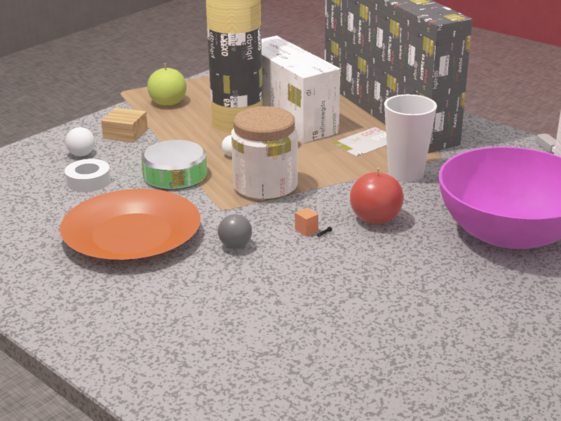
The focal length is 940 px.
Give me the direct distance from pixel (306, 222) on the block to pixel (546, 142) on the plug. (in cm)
40.7 centimetres
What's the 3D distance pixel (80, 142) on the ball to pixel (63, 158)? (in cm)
4 centimetres
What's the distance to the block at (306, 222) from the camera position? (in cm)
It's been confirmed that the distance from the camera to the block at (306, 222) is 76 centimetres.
76 centimetres
